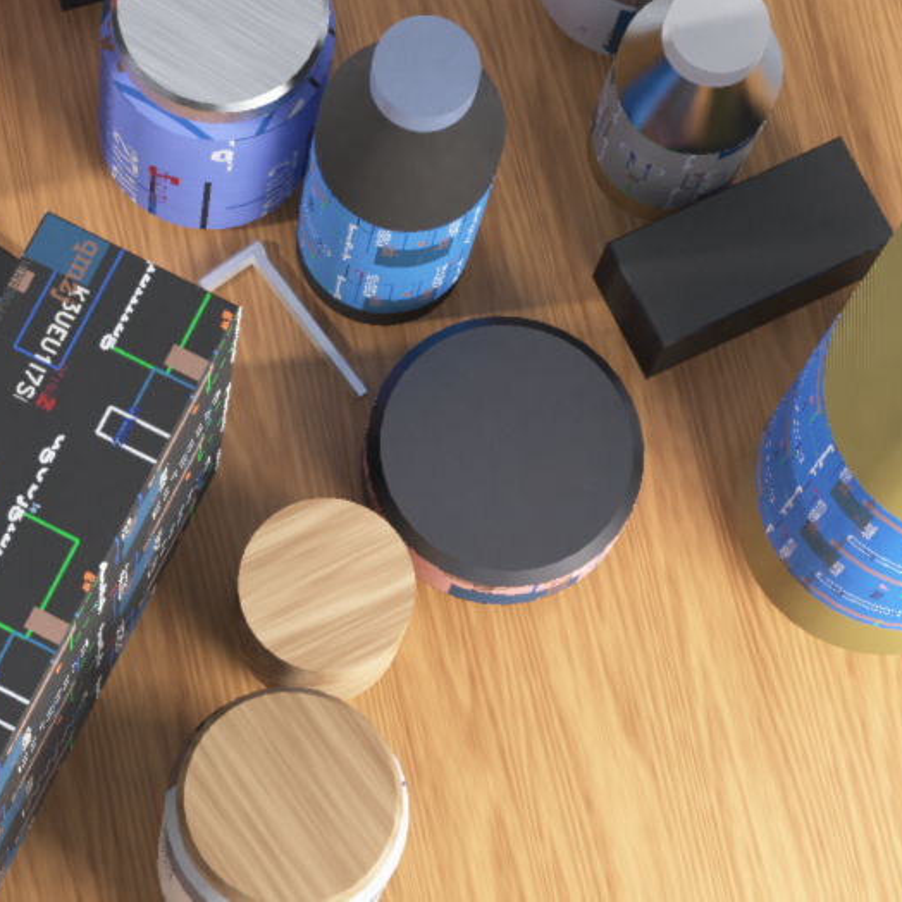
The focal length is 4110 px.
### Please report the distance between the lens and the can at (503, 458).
1.25 meters

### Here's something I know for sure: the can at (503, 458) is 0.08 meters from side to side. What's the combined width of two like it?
0.16 meters

